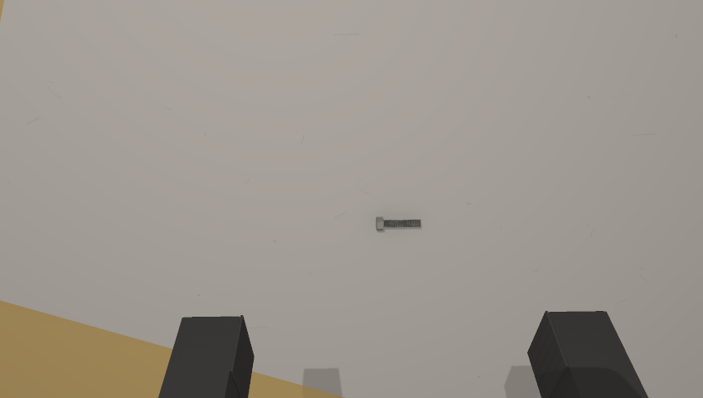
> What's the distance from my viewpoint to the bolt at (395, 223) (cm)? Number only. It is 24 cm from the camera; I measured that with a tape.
24
